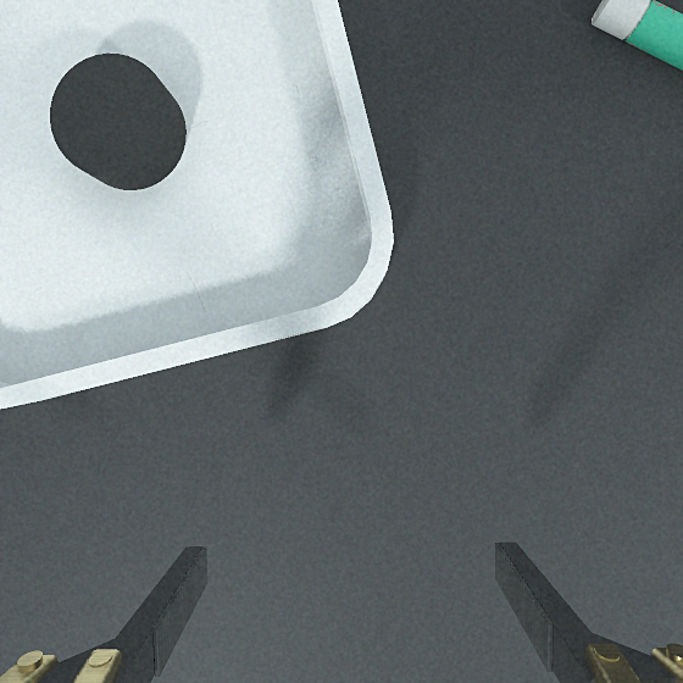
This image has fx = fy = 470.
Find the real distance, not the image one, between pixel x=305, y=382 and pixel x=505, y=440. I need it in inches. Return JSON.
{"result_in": 3.3}
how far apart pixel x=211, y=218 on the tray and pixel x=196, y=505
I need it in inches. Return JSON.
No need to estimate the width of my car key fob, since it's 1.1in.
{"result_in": 4.7}
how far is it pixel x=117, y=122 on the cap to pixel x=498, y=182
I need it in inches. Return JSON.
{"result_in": 5.8}
